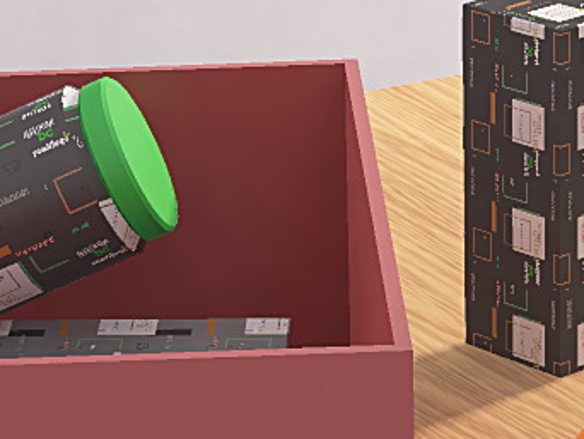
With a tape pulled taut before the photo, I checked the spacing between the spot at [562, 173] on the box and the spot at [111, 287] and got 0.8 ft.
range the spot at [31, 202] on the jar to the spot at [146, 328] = 0.3 ft.
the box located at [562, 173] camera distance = 6.6 ft.
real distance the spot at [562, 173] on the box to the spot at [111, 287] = 0.8 ft.
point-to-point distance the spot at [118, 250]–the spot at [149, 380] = 1 ft.
